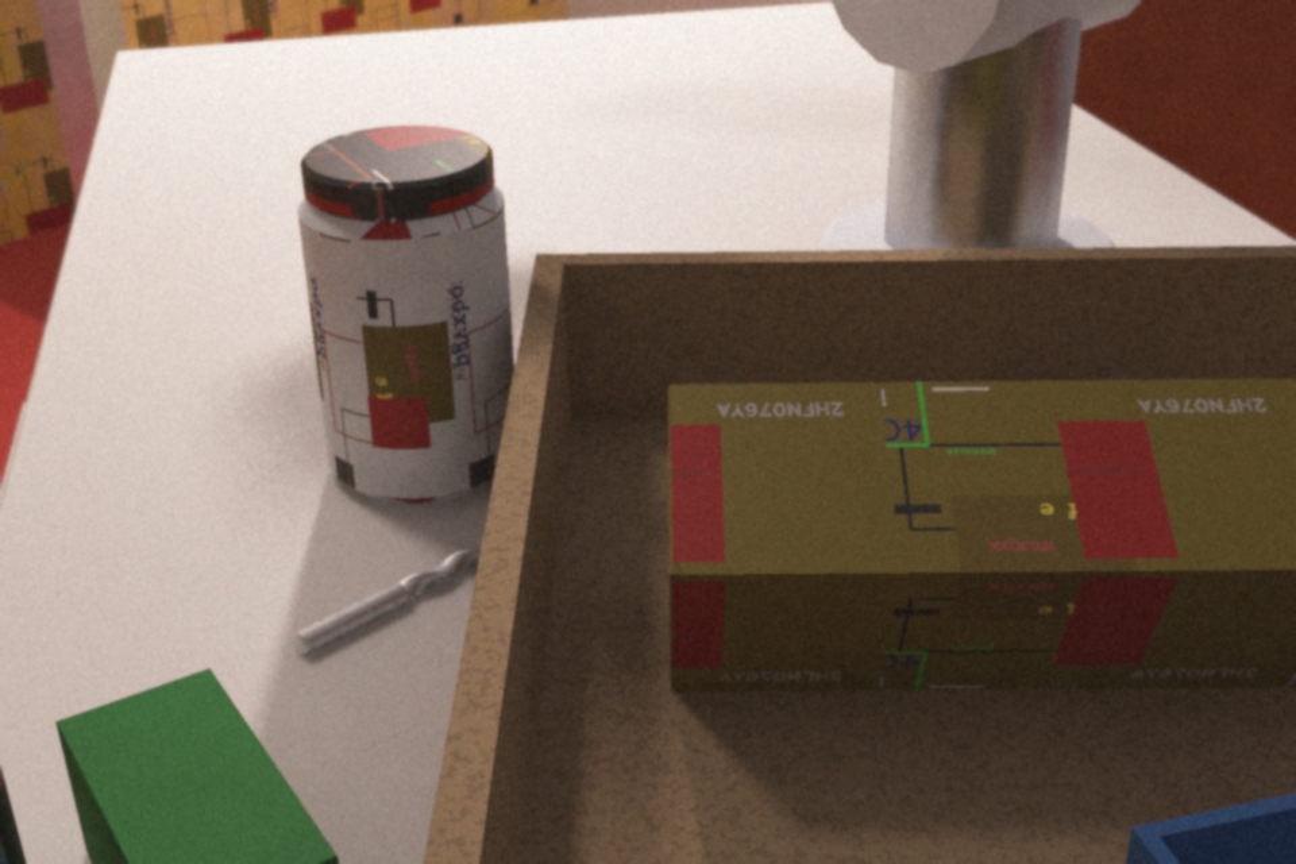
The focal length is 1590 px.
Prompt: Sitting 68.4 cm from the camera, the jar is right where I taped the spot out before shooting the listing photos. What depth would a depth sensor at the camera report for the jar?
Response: 68.4 cm

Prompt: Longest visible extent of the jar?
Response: 17.3 cm

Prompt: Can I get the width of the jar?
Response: 8.9 cm

